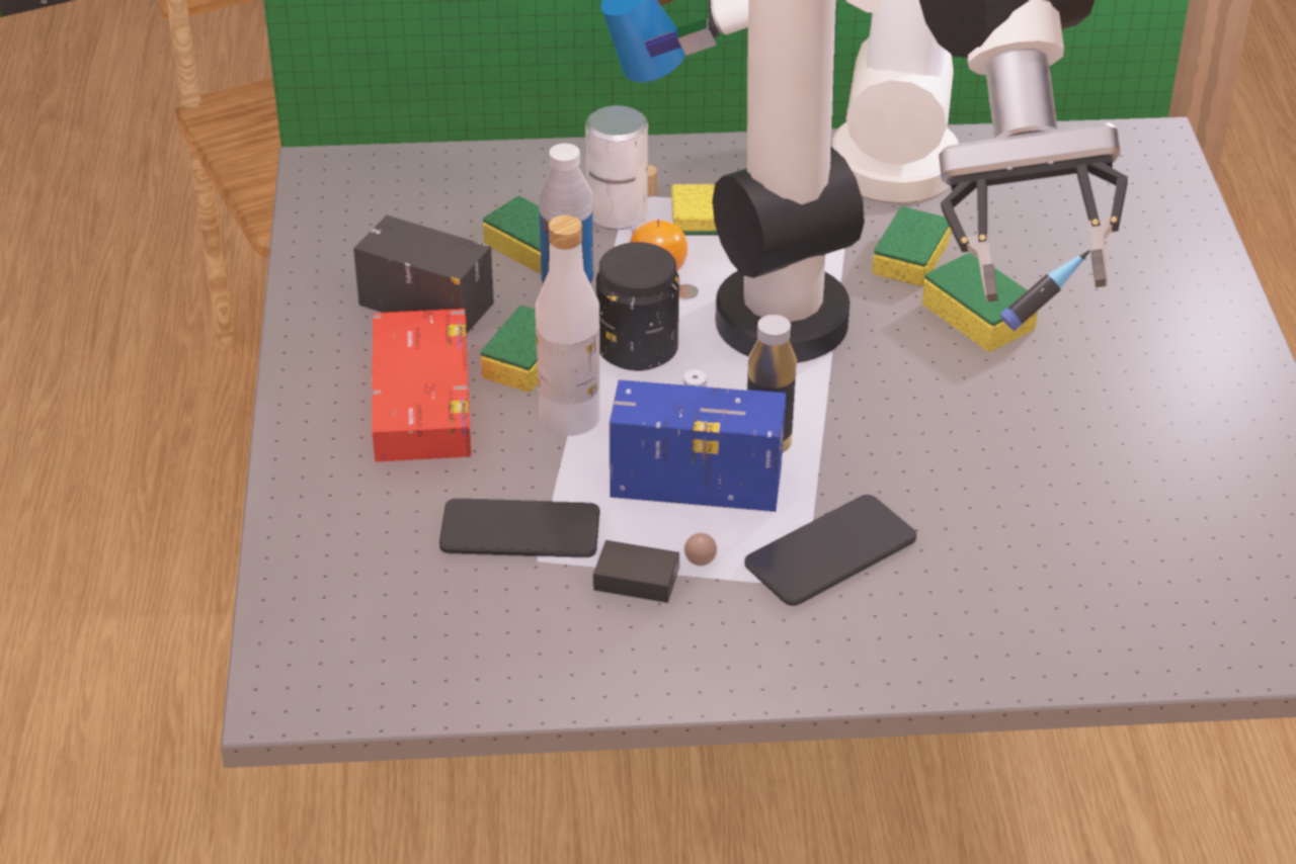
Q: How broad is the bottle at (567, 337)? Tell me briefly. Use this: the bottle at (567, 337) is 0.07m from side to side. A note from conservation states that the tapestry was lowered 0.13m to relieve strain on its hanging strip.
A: 0.07m
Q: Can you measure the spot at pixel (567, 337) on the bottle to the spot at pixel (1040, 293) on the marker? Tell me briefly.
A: Straight line: 0.57m.
